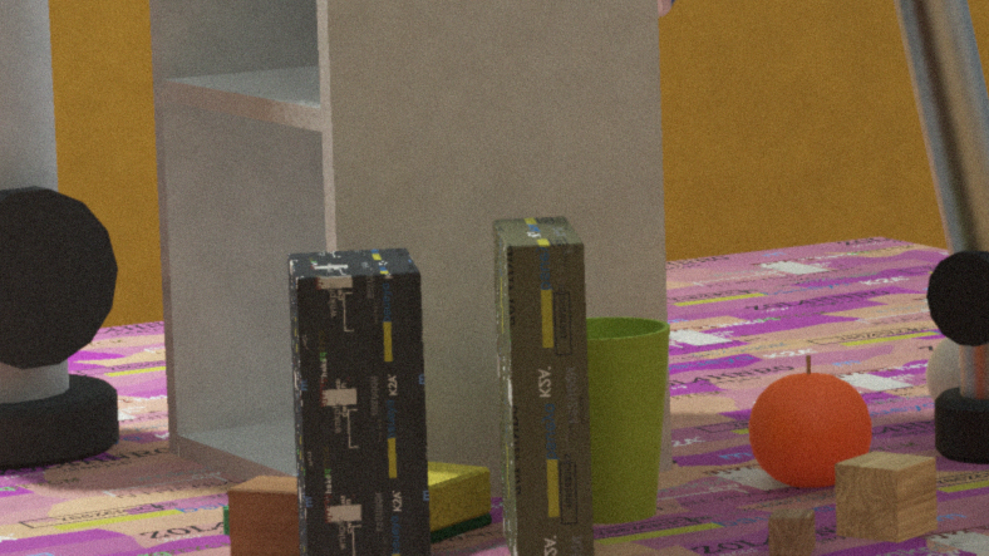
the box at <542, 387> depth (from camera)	7.2ft.
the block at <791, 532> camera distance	7.3ft.
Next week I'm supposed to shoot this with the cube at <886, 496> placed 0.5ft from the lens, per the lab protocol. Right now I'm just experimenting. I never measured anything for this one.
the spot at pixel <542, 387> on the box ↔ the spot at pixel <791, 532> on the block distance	0.5ft.
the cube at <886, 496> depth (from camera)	7.4ft.
